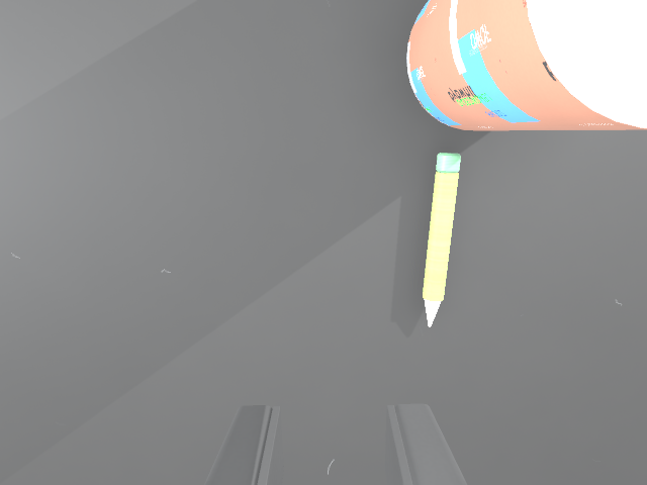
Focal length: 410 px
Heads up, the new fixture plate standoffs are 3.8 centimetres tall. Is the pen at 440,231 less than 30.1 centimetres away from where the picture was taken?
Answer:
Yep.
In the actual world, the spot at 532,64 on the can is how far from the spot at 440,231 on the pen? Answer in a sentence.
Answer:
As the crow flies, the spot at 532,64 on the can to the spot at 440,231 on the pen is 11.9 centimetres.
